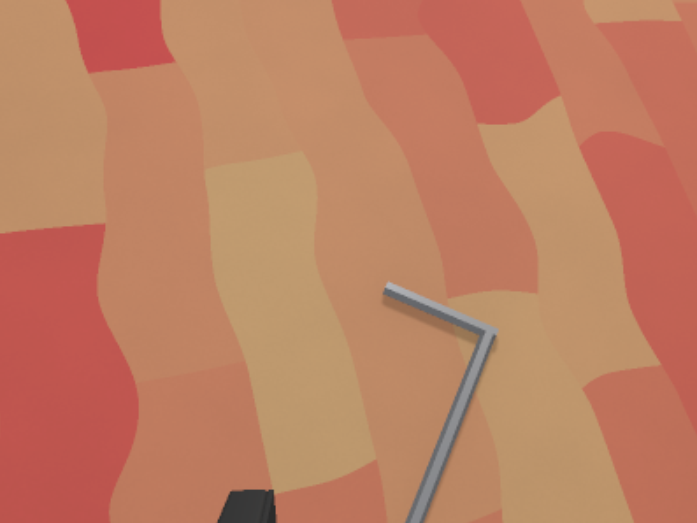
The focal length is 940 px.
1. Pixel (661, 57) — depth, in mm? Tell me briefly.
Pixel (661, 57) has a depth from the camera of 267 mm.
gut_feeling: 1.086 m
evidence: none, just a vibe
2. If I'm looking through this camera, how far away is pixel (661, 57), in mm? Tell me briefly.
In camera coordinates, pixel (661, 57) has a depth of 267 mm.
